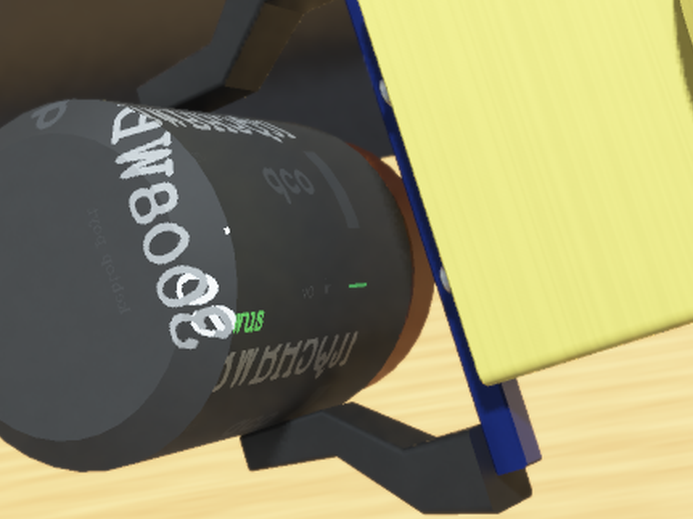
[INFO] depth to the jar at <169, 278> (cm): 23
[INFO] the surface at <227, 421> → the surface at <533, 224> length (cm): 6
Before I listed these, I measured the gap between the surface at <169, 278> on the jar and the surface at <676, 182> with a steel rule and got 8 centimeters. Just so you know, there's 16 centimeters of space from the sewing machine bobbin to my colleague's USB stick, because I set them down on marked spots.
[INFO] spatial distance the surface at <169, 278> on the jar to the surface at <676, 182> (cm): 8
